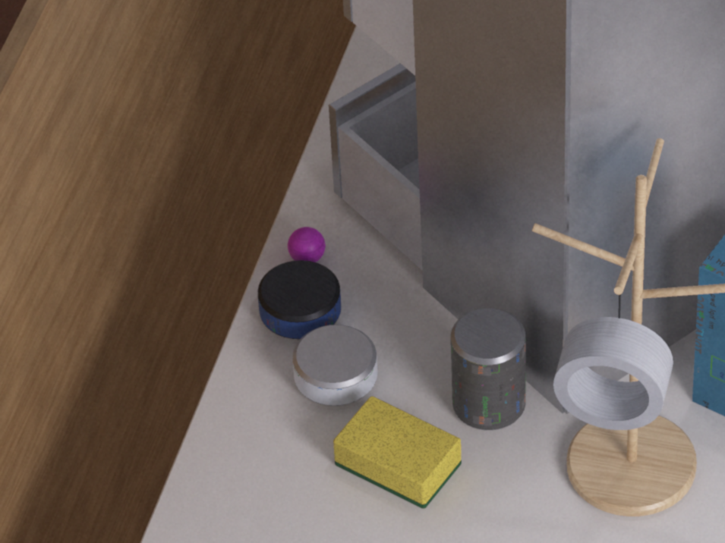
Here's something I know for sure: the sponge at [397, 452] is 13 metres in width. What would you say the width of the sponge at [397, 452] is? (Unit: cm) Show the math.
13 metres can't be right, so I'll go by the picture.
Distance ~ 336.7 cm
Opposite edges: (379, 487), (414, 416)
Size in pixels = sqrt((414 - 379)**2 + (487 - 416)**2) = 79 px
Focal length ~ 3410 px
Physical size = distance * size in pixels / focal length = 336.7 * 79 / 3410 = 7.8 cm
